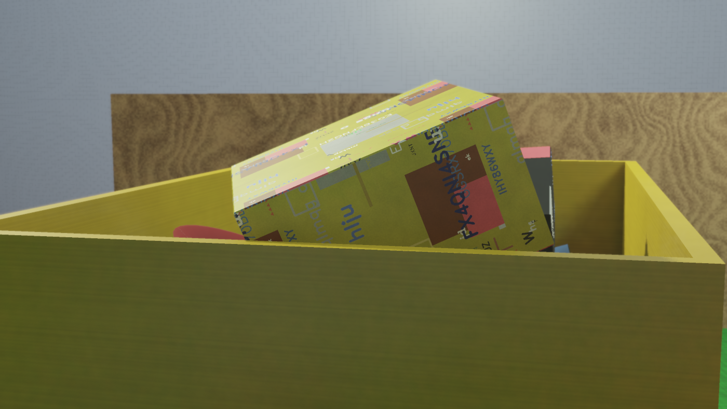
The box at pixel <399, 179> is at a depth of 0.449 m.
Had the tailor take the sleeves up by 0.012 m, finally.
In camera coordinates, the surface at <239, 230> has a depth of 0.867 m.
